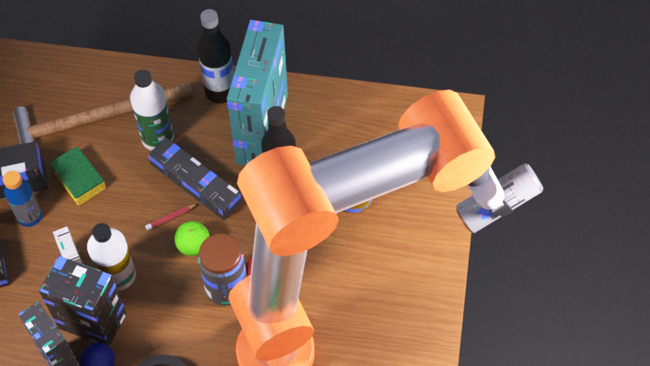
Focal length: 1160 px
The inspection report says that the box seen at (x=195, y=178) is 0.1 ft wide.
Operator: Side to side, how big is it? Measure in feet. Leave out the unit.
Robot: 0.1
